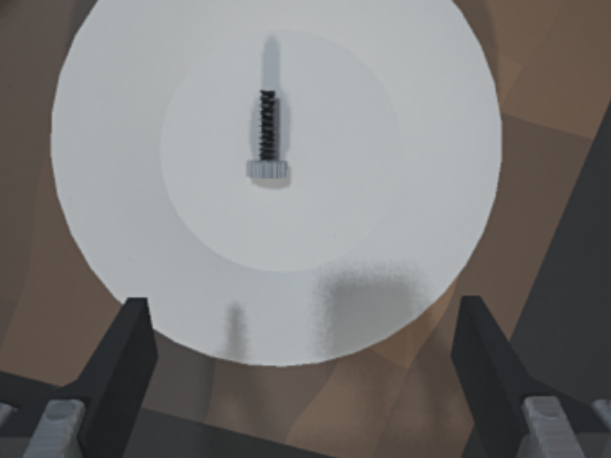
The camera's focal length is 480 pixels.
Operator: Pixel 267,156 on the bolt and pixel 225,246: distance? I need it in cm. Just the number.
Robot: 5.1
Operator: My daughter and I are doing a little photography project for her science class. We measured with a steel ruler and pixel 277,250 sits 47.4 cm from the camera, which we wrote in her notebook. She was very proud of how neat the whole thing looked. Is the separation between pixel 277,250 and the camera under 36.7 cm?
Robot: no
